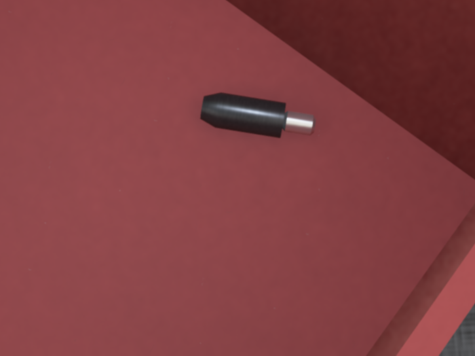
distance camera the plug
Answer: 50.5 centimeters
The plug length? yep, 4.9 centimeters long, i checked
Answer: 4.9 centimeters
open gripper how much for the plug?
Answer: 1.5 centimeters
